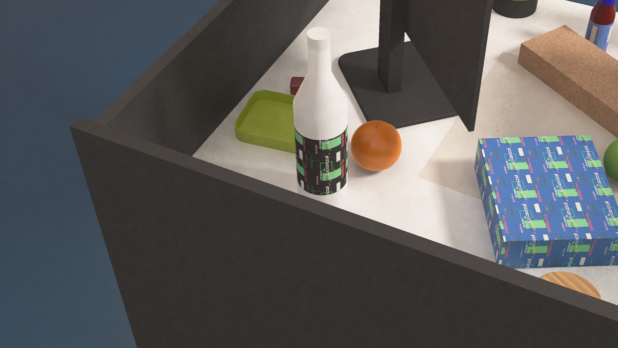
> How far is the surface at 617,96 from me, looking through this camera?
1359 mm.
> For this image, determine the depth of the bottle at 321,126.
1131 mm.
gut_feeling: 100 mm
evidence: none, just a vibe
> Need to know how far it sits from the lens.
1131 mm.
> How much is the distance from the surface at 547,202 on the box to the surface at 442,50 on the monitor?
264 mm.
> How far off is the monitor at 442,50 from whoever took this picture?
1211 mm.
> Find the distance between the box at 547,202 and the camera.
1173 mm.
